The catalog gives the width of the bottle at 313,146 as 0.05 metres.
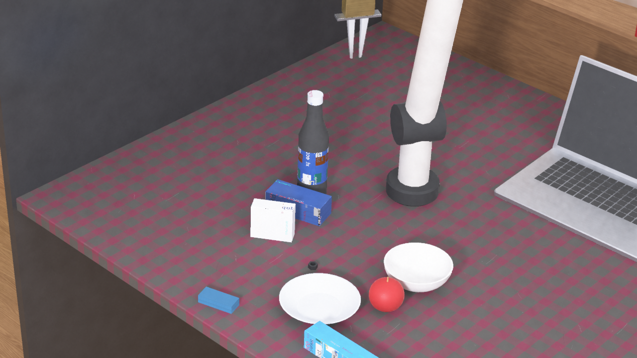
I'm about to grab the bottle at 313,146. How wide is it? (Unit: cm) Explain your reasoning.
True span ≈ 5.0 cm (as stated)
There's nothing to calculate: the width is 5.0 cm.
